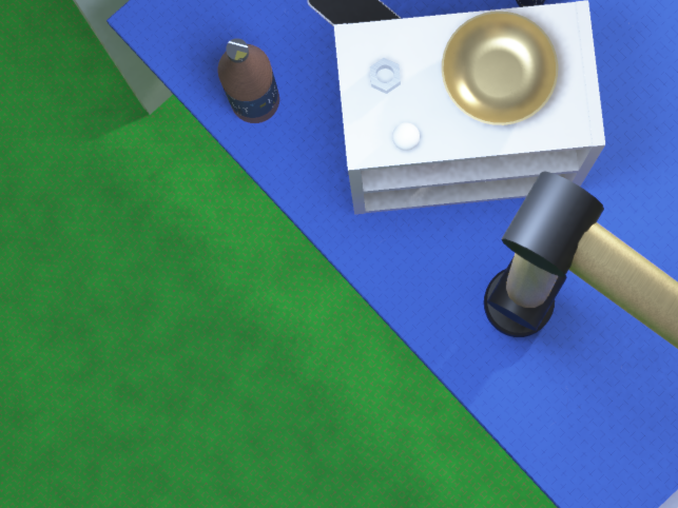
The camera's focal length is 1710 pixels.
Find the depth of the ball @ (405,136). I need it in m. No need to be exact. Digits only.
2.2

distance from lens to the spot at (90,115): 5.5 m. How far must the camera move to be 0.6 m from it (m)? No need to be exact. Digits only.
4.9

